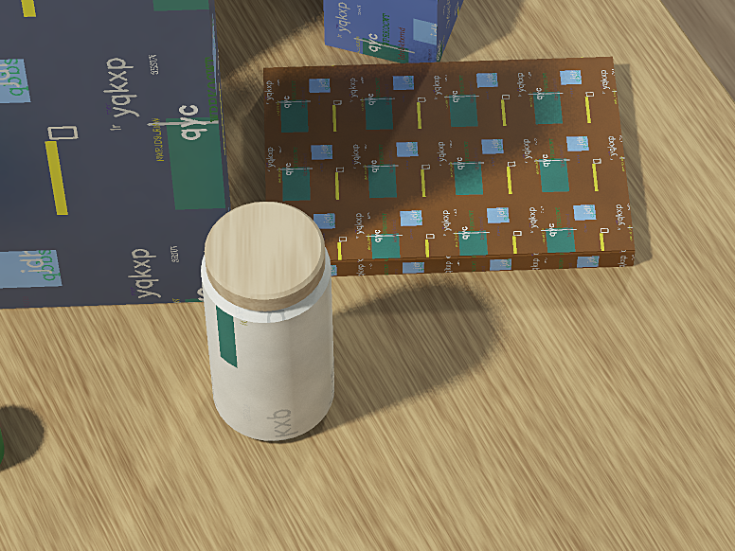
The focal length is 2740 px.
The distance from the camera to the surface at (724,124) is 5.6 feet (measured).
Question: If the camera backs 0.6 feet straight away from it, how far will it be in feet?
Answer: 6.2 feet

